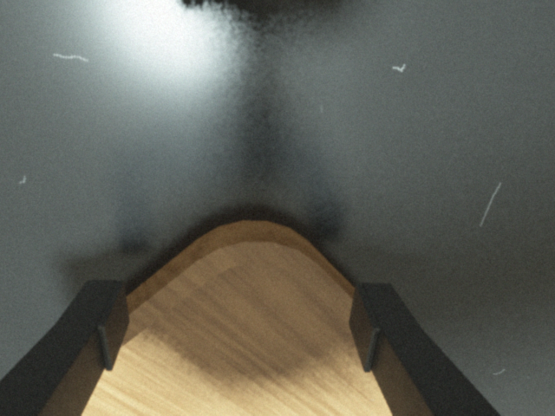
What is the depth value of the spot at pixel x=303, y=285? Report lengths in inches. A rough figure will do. 5 inches
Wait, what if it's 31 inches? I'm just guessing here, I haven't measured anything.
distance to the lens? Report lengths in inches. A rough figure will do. 5 inches
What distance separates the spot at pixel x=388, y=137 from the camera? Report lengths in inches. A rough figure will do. 5 inches
